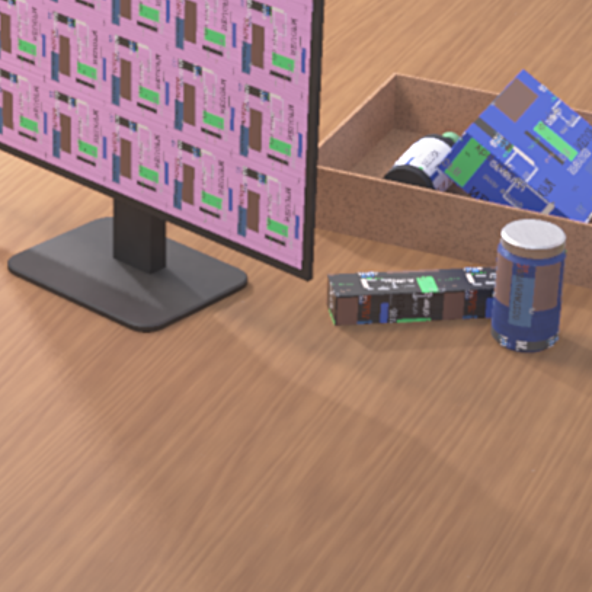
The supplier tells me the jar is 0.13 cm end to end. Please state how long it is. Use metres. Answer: It looks closer to 0.13 metres, so I'd double-check that 0.13 cm.
